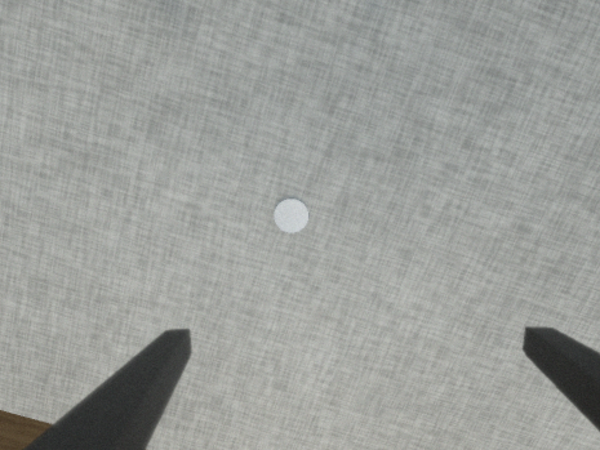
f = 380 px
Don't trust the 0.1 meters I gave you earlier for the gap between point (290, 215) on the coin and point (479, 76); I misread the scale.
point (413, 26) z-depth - 0.18 meters.
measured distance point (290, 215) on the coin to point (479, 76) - 0.11 meters.
